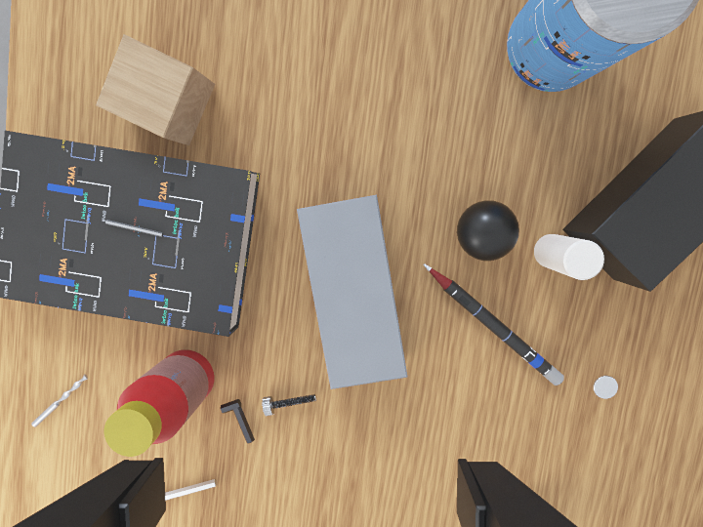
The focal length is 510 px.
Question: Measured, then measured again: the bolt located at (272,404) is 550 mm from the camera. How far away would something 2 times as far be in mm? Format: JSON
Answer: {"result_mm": 1100}

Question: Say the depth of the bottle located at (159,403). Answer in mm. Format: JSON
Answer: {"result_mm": 450}

